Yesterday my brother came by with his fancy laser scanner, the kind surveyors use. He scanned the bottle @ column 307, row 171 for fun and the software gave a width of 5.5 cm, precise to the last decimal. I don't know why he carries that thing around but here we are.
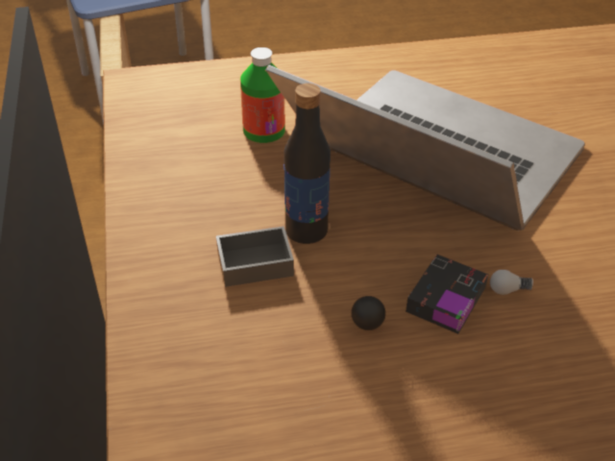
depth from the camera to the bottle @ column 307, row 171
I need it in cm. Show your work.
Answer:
True span = 5.5 cm (given)
Edges: (284, 163), (330, 163)
Apparent span = 330 - 284 = 46 px
Focal length ≈ 830 px
Distance from the camera = focal length × true span / apparent span = 830 × 5.5 / 46 = 99.2 cm
